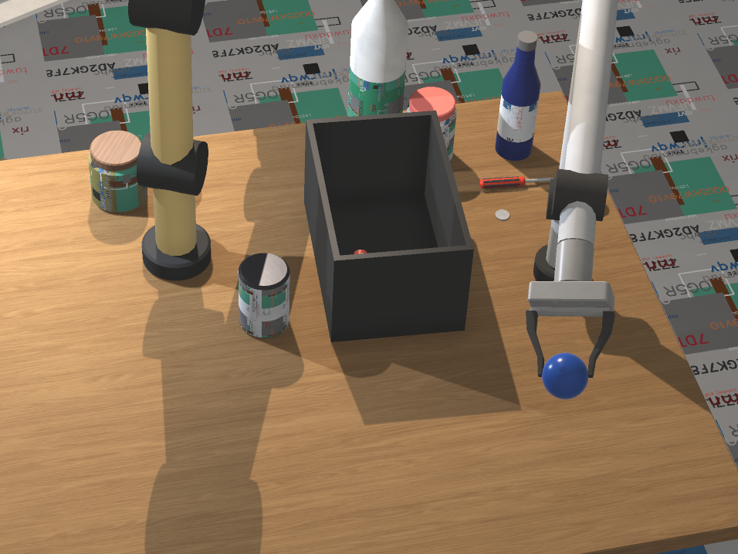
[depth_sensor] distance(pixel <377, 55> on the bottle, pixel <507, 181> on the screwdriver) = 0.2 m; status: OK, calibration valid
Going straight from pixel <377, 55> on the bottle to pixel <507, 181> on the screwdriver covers 0.2 m.
